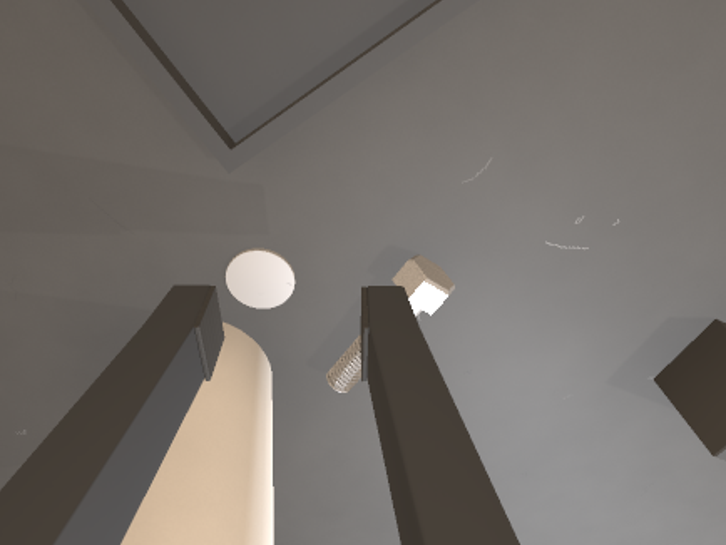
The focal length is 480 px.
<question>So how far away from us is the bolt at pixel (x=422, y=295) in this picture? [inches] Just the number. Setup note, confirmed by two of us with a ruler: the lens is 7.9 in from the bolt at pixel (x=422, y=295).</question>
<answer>7.9</answer>
